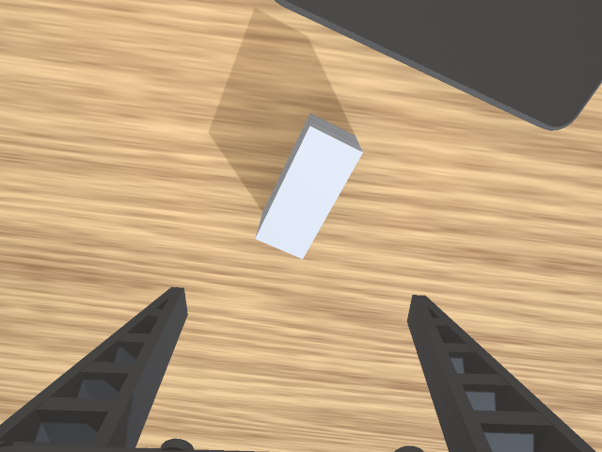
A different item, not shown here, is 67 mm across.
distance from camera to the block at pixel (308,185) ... 158 mm
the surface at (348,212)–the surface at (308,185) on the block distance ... 44 mm
